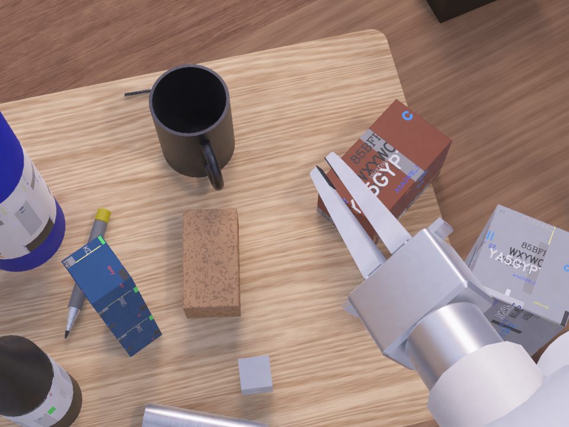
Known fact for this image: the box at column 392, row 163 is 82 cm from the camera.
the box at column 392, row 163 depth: 82 cm.
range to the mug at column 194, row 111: 92 cm.
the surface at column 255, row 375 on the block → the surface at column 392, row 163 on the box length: 22 cm.
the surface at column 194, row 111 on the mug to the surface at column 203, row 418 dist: 30 cm.
